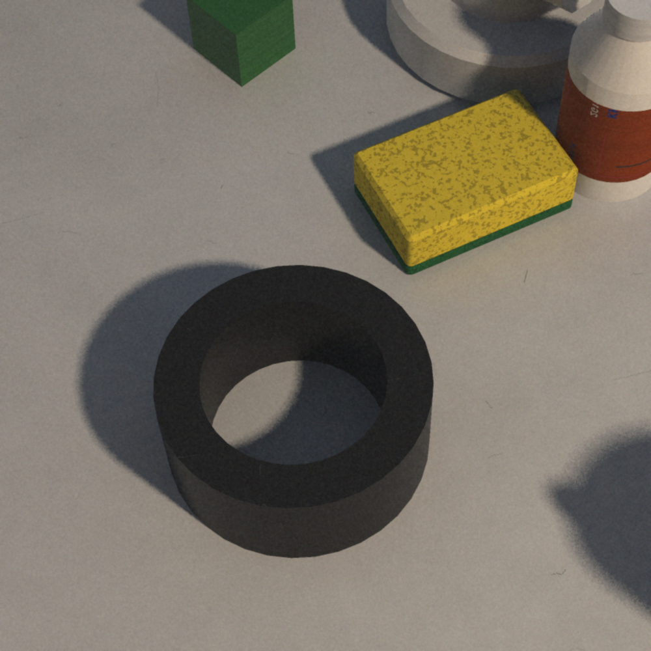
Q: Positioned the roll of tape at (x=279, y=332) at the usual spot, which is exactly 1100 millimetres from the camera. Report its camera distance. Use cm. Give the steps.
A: Depth ≈ 110.0 cm (as stated)
Answer: 110.0 cm
